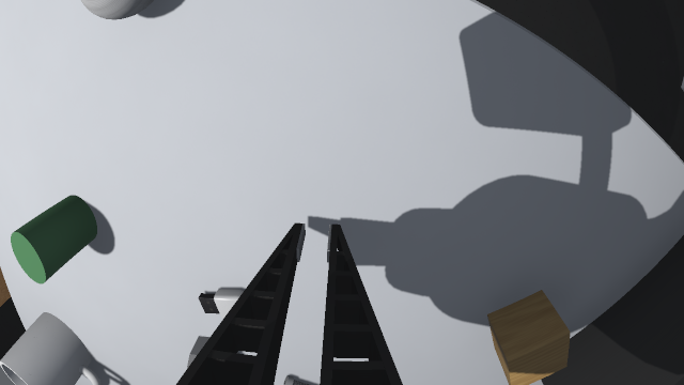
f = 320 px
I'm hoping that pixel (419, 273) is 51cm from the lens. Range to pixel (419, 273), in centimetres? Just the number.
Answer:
15.6
